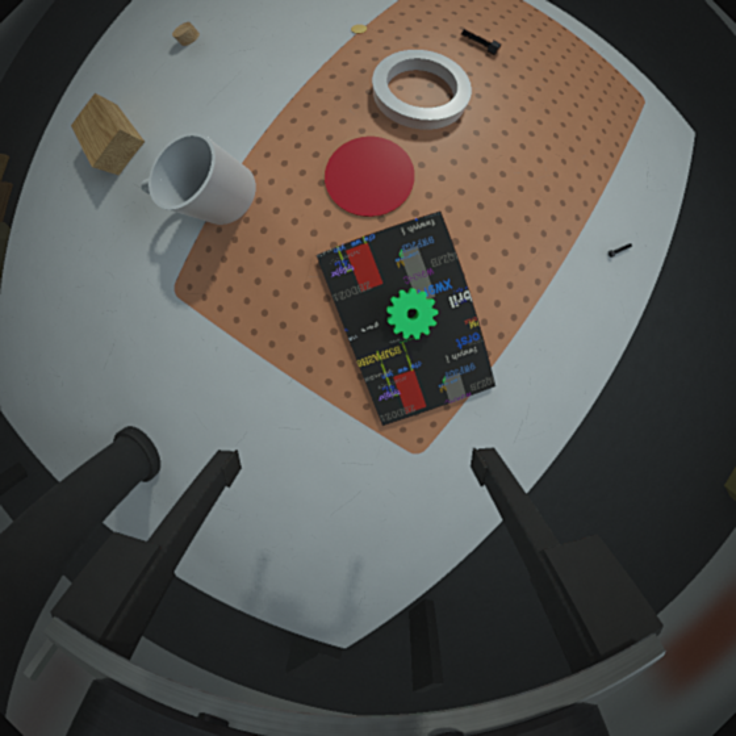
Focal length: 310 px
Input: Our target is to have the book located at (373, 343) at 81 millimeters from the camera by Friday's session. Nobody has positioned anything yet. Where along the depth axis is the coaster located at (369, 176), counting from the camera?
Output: about 278 millimeters
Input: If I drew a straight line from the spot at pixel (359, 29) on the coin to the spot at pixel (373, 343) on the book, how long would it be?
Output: about 402 millimeters
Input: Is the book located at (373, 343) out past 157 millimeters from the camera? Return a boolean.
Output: true
